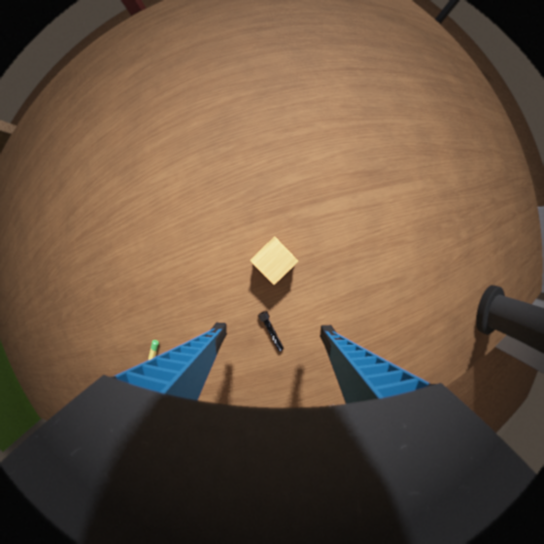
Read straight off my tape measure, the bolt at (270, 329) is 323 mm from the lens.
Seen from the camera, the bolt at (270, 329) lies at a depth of 323 mm.
